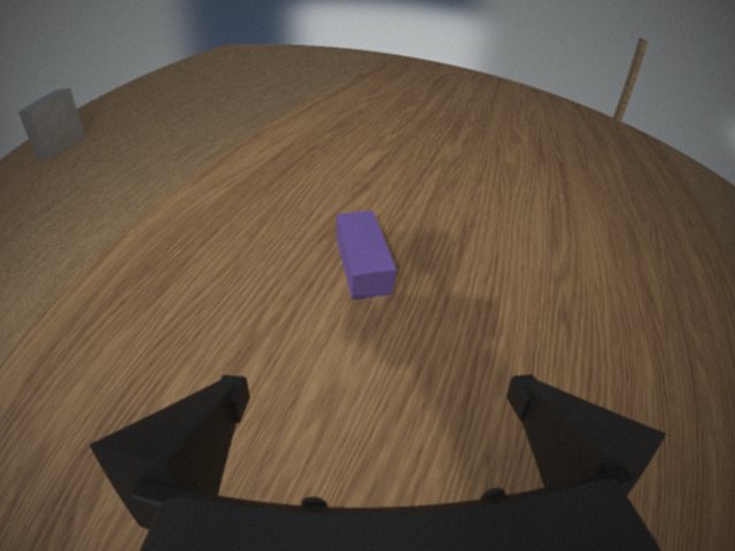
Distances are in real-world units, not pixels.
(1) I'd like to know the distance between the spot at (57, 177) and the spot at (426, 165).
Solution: 267.2 cm
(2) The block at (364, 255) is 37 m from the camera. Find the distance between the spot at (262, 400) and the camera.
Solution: 29.4 cm
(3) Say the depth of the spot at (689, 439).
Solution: 25.8 cm
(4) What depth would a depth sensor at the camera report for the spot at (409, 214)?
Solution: 49.2 cm
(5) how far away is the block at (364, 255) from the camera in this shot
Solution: About 37 cm, going by the photo. Is 37 m a typo?
